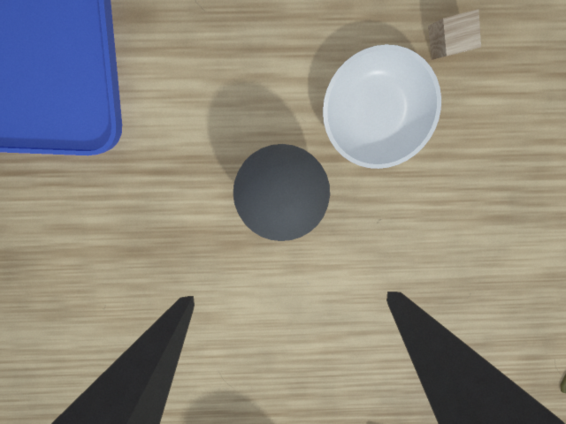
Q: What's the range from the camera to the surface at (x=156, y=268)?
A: ~29 cm
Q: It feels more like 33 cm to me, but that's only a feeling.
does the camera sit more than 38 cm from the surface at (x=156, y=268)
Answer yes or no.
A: no
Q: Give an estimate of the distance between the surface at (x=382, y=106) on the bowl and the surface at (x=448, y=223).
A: ~11 cm
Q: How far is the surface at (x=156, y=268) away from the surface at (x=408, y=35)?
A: ~26 cm
